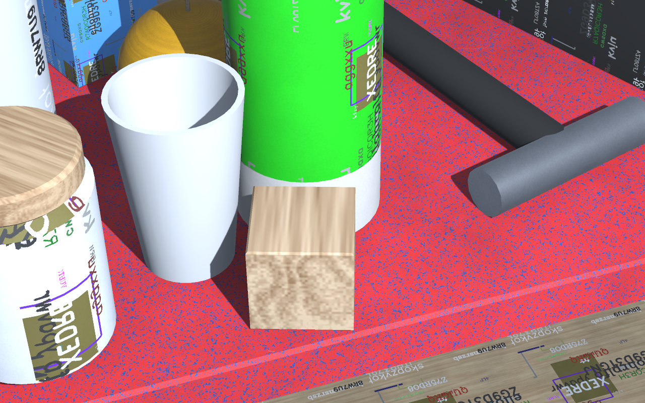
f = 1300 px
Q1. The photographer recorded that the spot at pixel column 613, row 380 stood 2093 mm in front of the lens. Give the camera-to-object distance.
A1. No need to estimate: it's 2093 mm.

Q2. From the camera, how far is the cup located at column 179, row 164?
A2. That's 692 mm.

